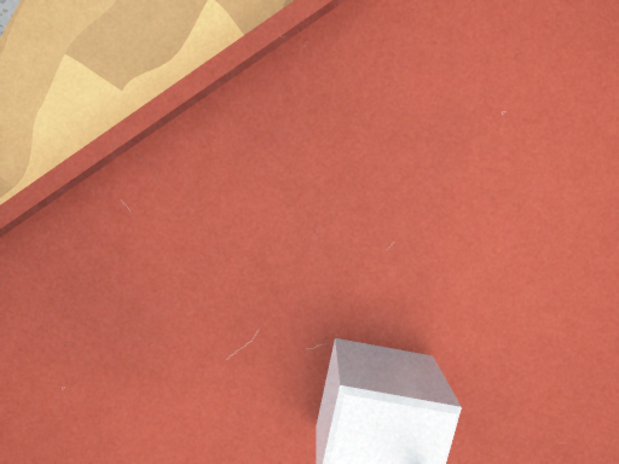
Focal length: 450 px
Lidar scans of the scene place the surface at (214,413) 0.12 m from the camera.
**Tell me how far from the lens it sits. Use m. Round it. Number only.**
0.12

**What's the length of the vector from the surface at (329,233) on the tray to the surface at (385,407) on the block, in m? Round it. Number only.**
0.04

